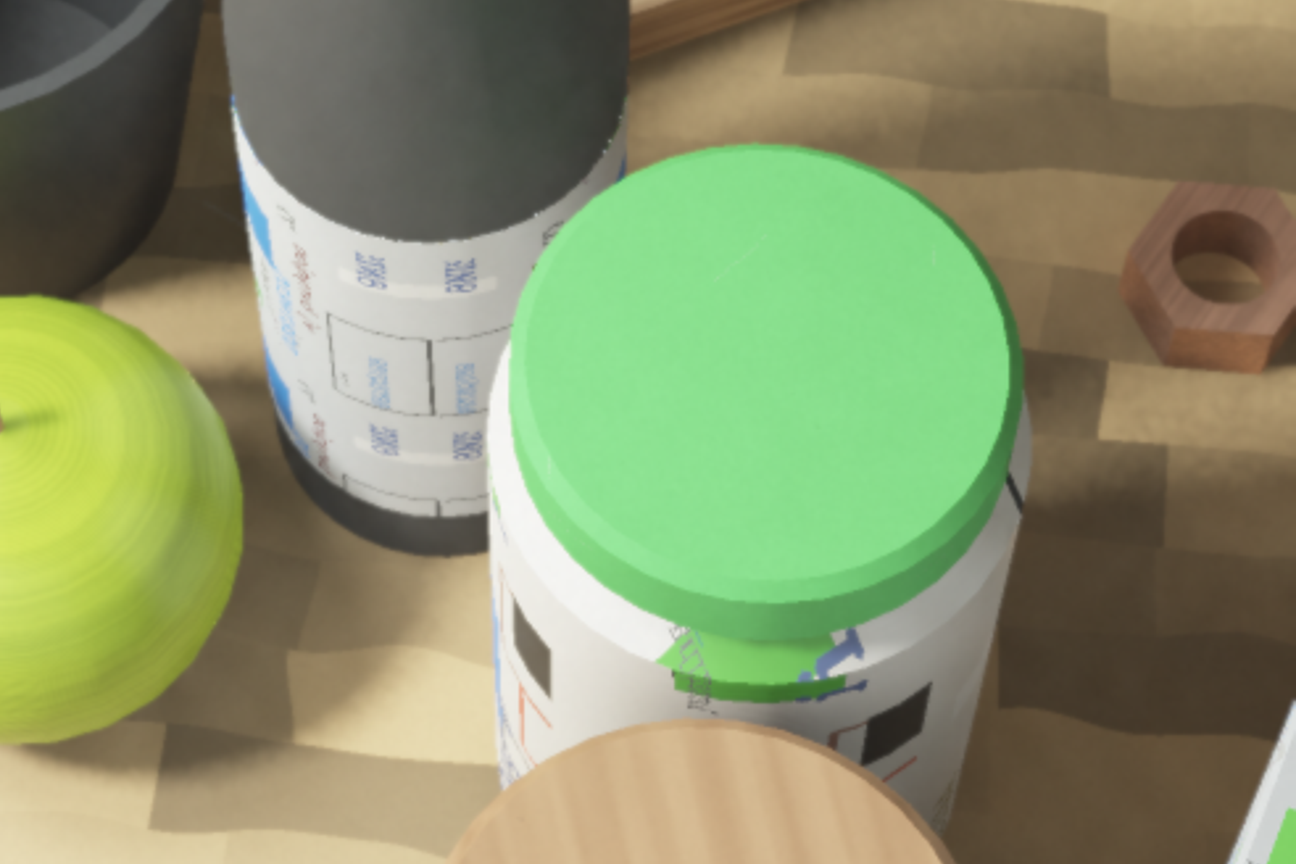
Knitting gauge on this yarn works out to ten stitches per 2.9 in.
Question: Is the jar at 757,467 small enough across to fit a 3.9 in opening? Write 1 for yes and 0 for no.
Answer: 1

